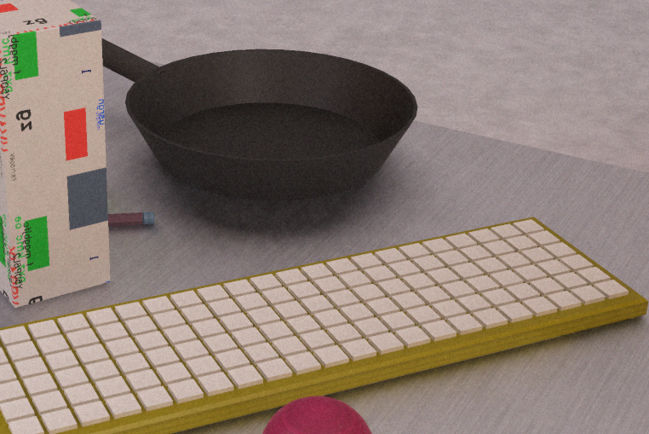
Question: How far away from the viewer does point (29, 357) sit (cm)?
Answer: 79.4 centimetres

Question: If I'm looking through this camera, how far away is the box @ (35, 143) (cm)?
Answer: 83.1 centimetres

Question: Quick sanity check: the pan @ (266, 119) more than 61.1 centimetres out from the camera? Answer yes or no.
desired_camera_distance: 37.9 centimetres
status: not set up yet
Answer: Yes

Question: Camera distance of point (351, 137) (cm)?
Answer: 113.3 centimetres

